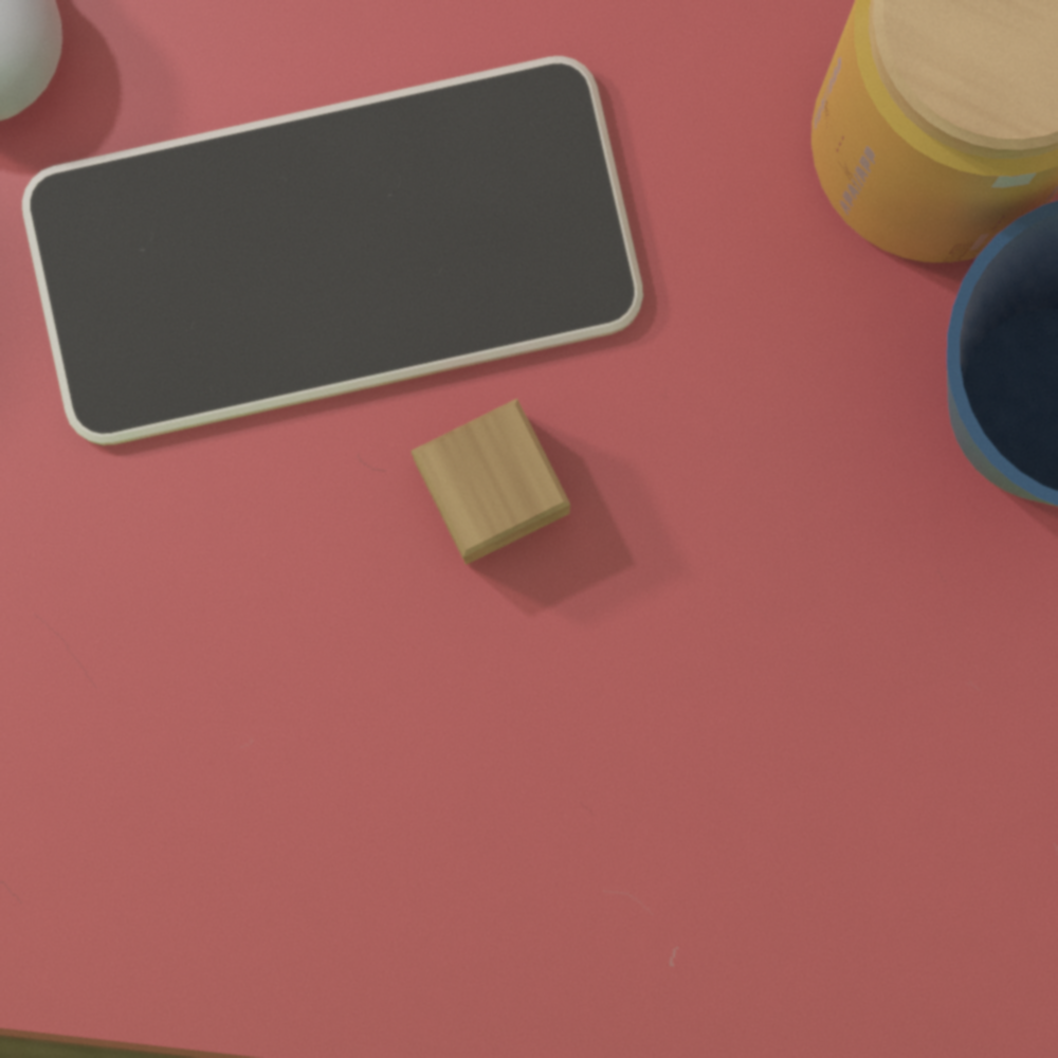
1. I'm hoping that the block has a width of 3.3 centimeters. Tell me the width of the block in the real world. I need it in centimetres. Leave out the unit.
3
